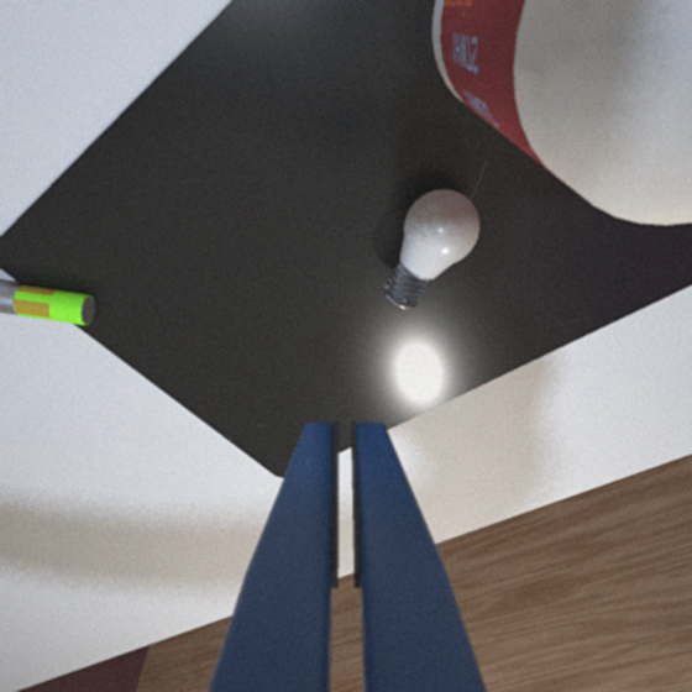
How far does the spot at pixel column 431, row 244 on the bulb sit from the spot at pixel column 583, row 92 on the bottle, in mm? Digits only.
104
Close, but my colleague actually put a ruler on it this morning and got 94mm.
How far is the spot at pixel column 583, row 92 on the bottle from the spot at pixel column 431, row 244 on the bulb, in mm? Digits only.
94
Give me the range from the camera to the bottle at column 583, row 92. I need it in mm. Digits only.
59
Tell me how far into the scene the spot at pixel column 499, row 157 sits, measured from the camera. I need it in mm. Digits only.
160
